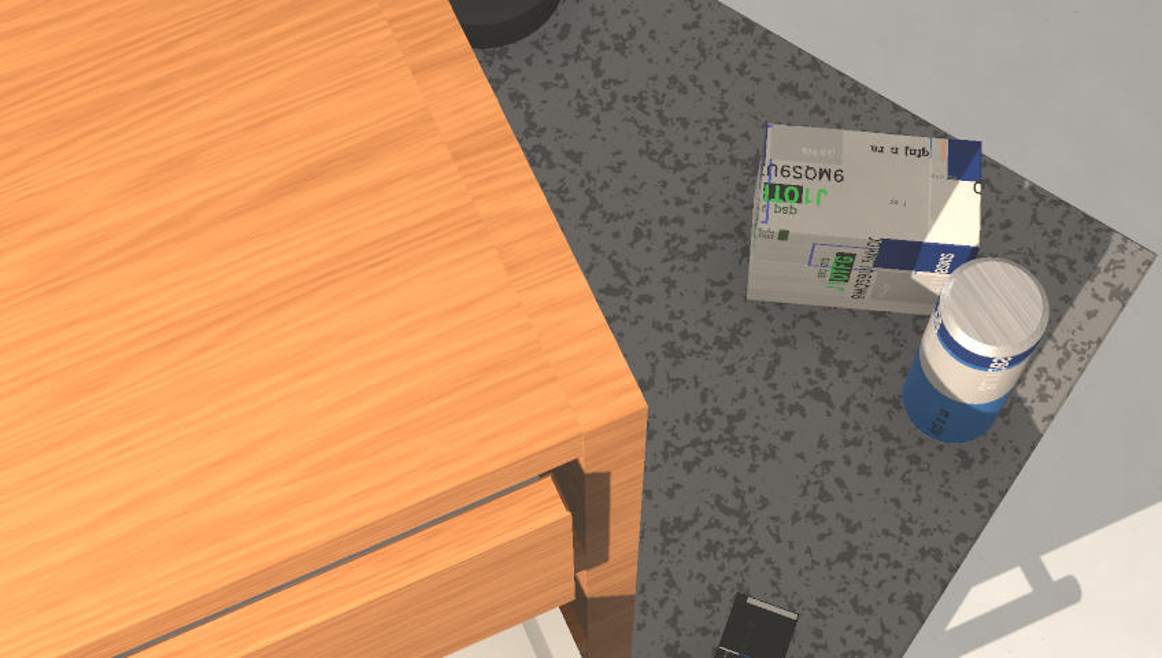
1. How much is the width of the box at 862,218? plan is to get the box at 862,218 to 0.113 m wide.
0.115 m
